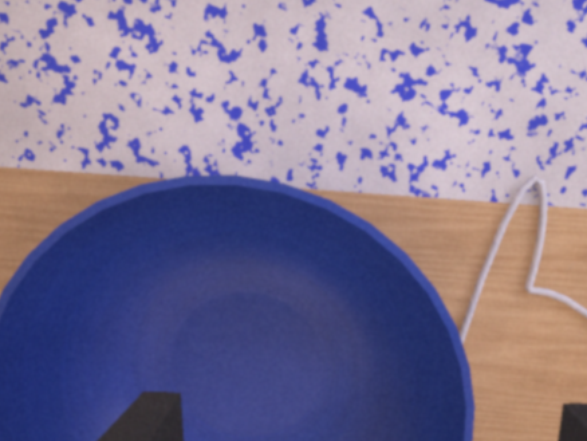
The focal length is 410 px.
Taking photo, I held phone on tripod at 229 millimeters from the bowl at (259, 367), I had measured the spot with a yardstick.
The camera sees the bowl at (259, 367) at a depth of 229 millimeters.
